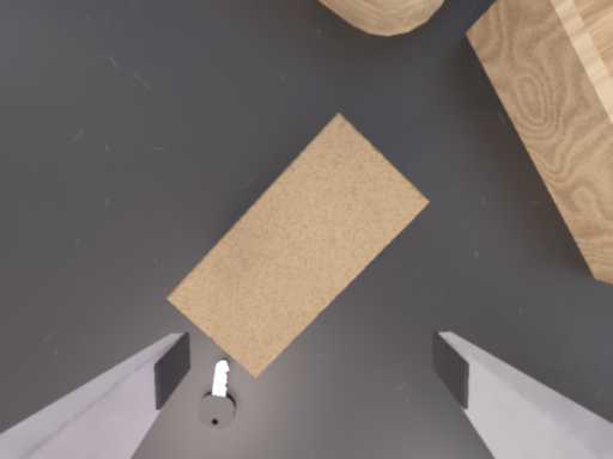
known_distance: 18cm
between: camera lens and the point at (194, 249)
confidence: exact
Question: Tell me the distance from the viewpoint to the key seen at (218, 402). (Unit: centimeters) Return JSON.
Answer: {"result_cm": 18.6}

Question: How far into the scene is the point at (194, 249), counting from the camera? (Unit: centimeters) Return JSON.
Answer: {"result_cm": 18}

